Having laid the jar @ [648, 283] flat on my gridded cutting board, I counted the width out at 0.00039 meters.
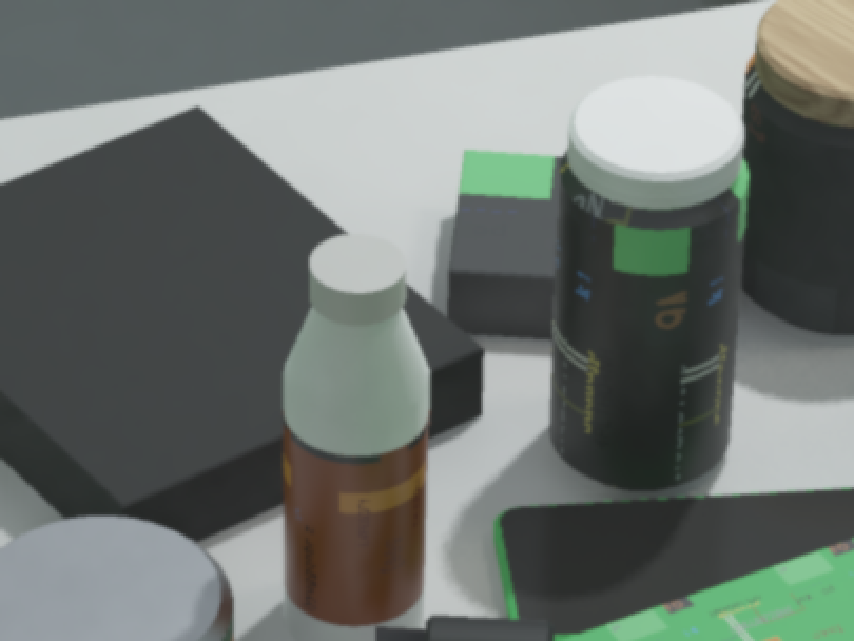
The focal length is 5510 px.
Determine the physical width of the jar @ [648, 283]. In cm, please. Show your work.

0.00039 meters can't be right, so I'll go by the picture.
Depth ≈ 182.0 cm
Edges: (555, 278), (739, 288)
Size in pixels = sqrt((739 - 555)^2 + (288 - 278)^2) = 184 px
Physical size = depth * size in pixels / focal length = 182.0 * 184 / 5510 = 6.1 cm
